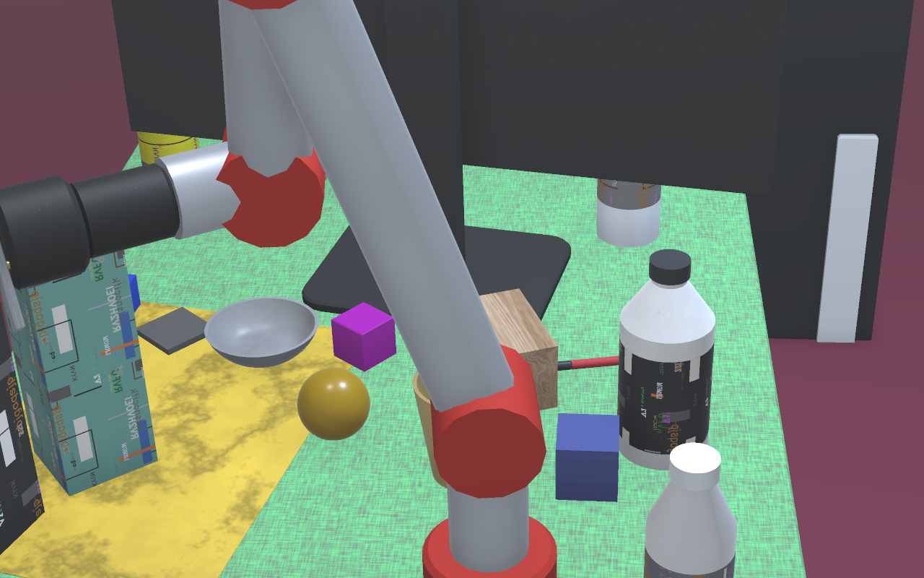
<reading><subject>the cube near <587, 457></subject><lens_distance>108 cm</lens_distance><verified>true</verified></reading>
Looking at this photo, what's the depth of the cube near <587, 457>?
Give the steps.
Depth ≈ 108.0 cm (as stated)
Answer: 108.0 cm
